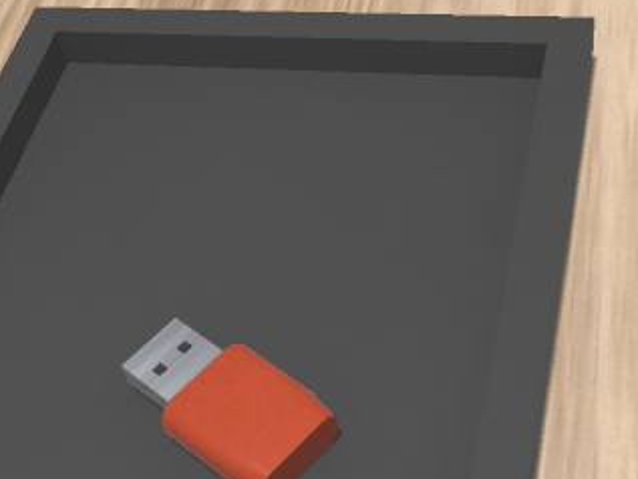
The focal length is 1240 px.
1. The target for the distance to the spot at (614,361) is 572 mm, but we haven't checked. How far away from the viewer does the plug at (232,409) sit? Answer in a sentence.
The camera sees the plug at (232,409) at a depth of 180 mm.
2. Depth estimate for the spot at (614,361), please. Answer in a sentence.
The camera sees the spot at (614,361) at a depth of 189 mm.
